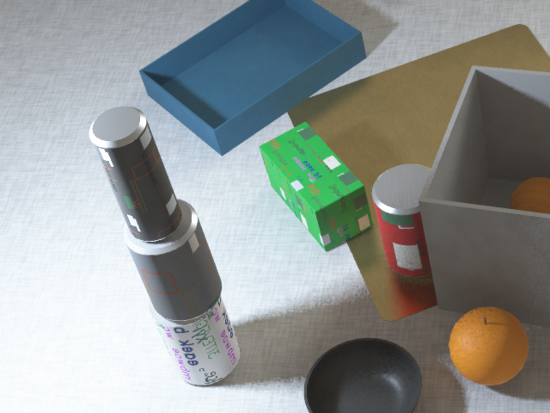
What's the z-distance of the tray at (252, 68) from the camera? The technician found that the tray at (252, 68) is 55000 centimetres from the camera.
It looks closer to 174 centimetres, so I'd double-check that 55000 centimetres.
